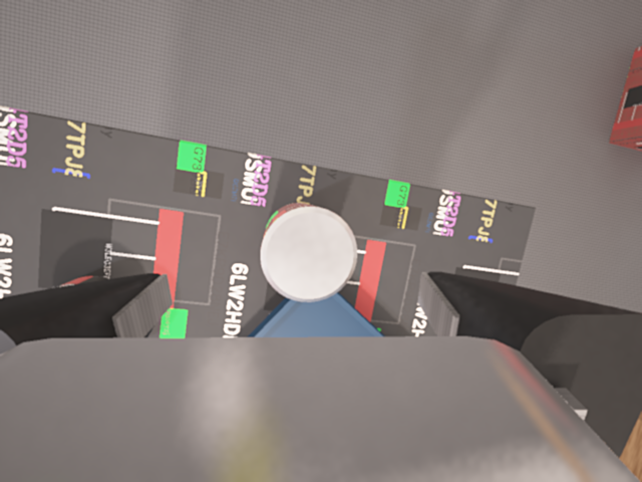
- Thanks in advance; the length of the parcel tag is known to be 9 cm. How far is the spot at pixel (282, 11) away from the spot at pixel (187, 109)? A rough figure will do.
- approximately 51 cm
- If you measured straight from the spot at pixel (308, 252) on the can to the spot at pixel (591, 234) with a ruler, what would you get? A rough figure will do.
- approximately 183 cm
